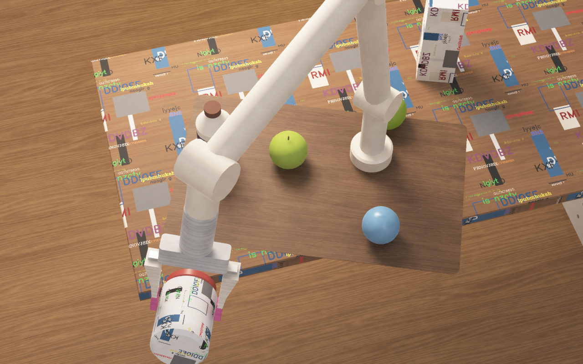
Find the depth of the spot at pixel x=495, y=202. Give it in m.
1.83
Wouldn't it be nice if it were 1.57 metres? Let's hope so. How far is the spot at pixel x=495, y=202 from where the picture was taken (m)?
1.83
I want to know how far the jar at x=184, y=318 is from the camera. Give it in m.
1.46
